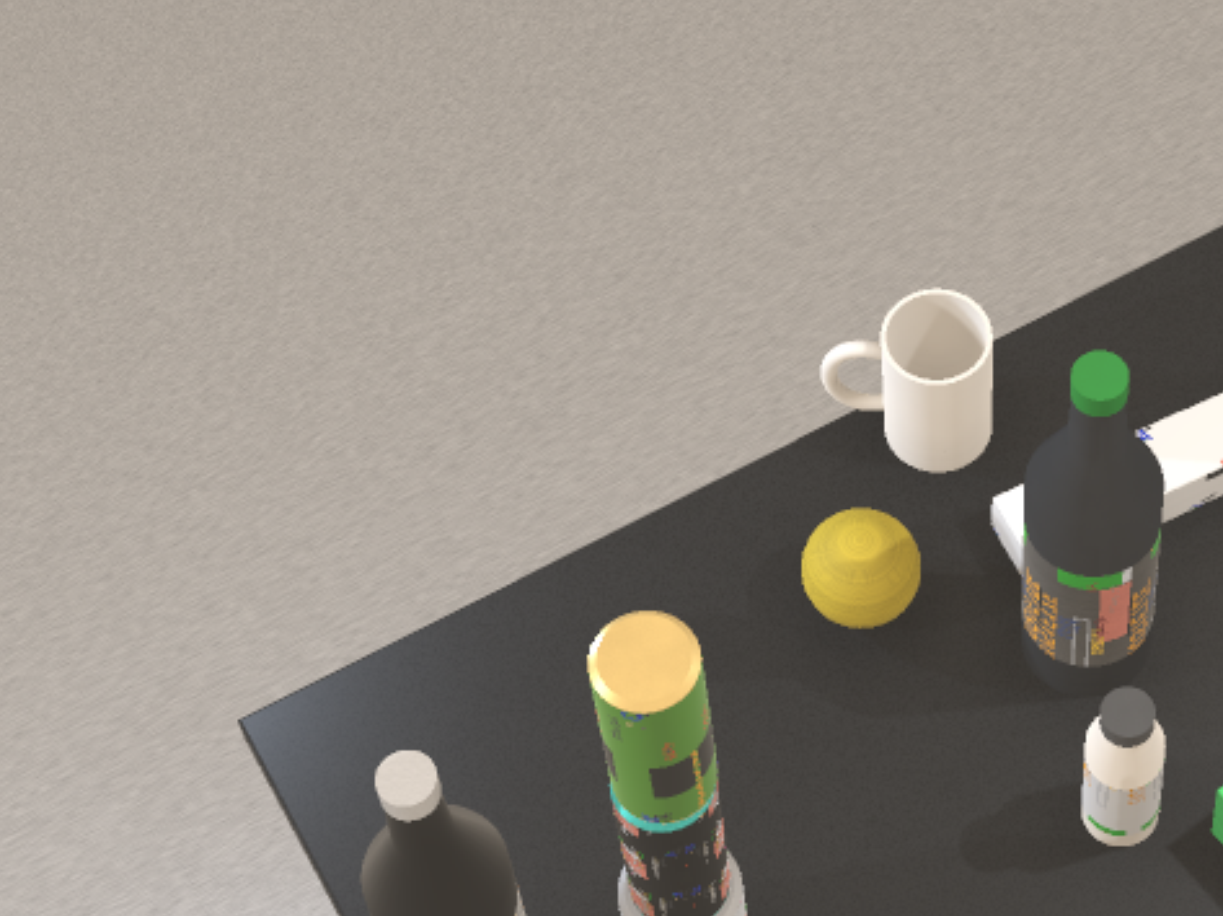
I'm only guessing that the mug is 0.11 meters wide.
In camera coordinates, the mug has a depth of 2.17 meters.
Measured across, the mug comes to 0.09 meters.
